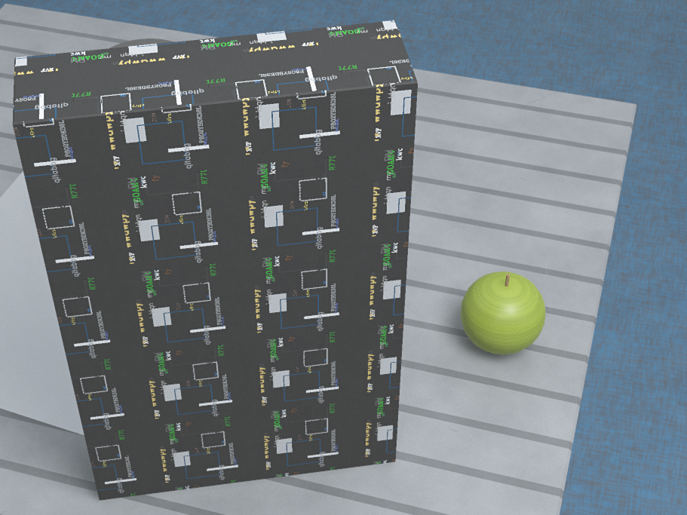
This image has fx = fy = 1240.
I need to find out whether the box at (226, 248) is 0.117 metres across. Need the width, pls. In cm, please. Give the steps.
Distance ~ 67.0 cm
Edges: (48, 279), (408, 244)
Size in the image = sqrt((408 - 48)**2 + (279 - 244)**2) = 362 px
Physical size = distance * size in the image / focal length = 67.0 * 362 / 1240 = 19.6 cm
